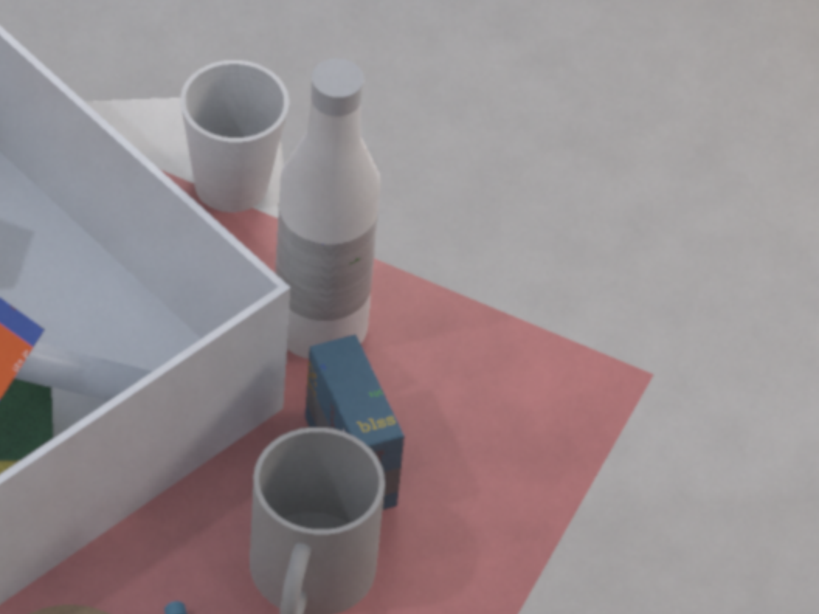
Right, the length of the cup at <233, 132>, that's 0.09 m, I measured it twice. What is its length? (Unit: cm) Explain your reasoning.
Physical size = 9.0 cm (from the question)
No estimate is needed, so the answer is 9.0 cm.
